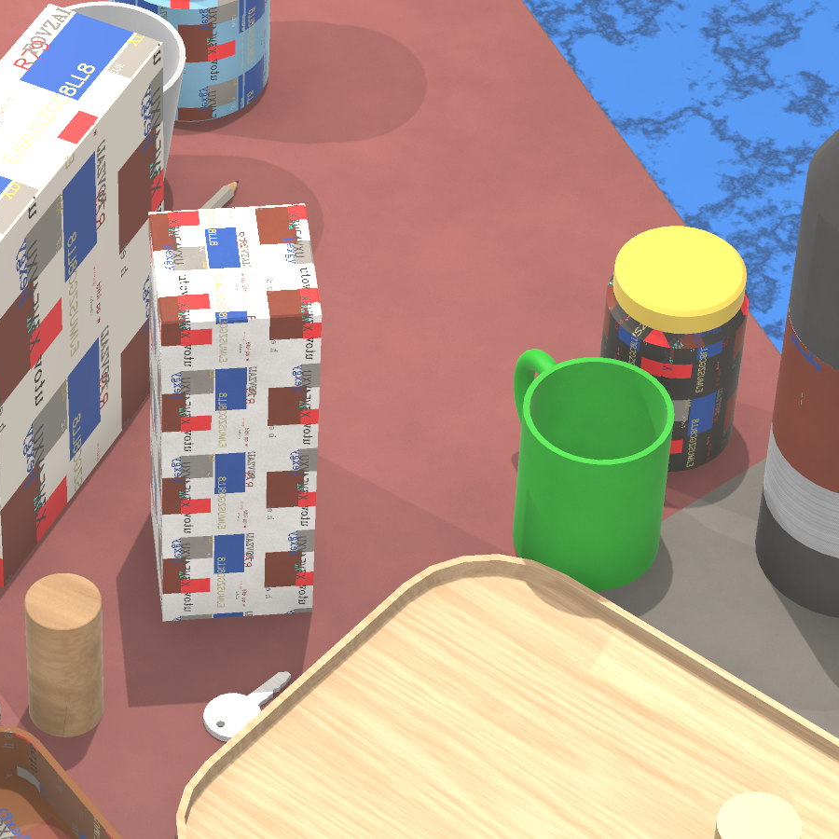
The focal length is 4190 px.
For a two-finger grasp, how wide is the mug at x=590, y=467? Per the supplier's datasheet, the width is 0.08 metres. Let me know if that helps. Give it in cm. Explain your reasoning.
True size ≈ 8.0 cm (from the question)
Answer: 8.0 cm
